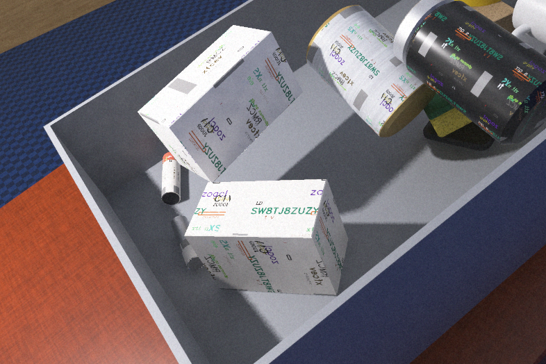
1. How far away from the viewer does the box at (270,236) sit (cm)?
43 cm
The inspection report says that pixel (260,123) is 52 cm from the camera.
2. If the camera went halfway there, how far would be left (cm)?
26 cm
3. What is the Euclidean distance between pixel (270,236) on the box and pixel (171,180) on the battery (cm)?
23 cm
